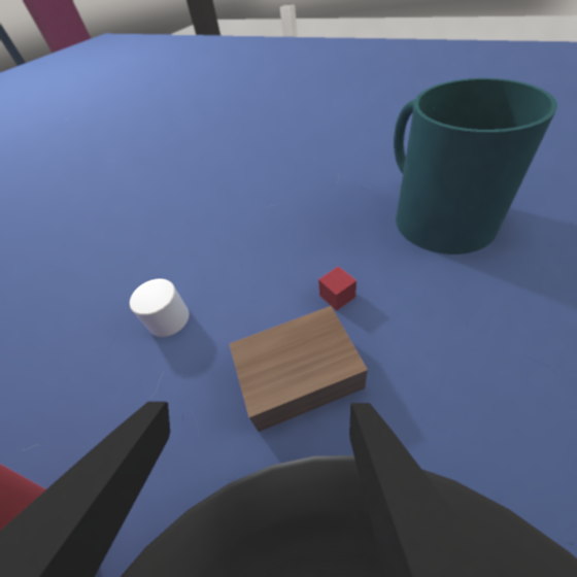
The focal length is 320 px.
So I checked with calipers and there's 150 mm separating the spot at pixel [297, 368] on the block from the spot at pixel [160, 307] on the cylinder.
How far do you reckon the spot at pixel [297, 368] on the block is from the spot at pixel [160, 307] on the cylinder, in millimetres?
150
